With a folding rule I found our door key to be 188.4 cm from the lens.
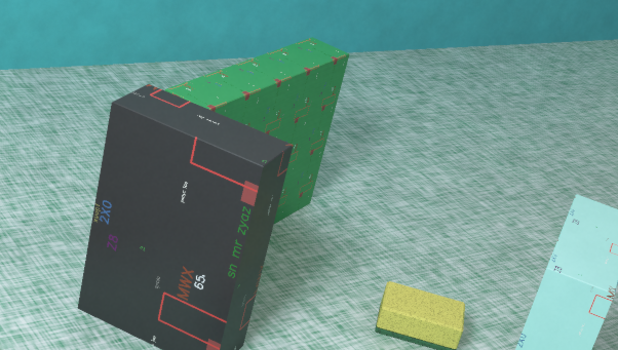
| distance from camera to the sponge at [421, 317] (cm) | 121.6 |
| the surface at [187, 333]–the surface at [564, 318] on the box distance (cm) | 35.4 |
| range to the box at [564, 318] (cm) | 99.3 |
